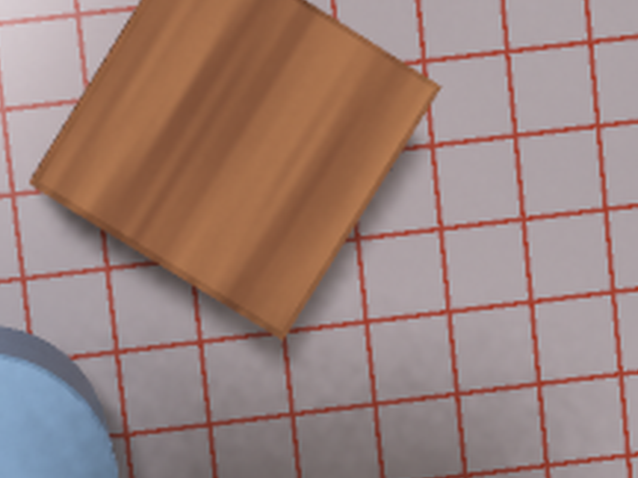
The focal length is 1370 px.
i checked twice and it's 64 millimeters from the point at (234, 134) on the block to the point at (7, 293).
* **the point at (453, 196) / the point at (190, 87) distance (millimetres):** 72
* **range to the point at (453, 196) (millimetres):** 260
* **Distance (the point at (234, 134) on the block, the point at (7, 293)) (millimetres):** 64
